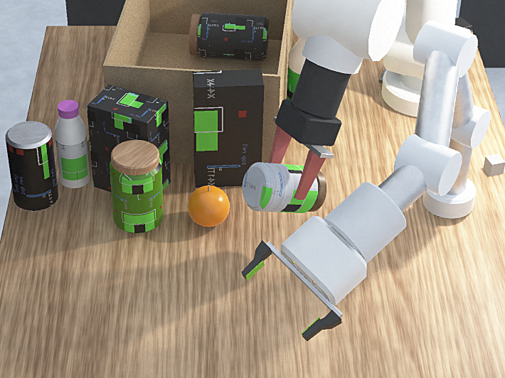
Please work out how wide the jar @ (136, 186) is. About 0.07 meters.
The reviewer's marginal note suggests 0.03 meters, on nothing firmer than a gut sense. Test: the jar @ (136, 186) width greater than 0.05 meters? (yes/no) Yes.
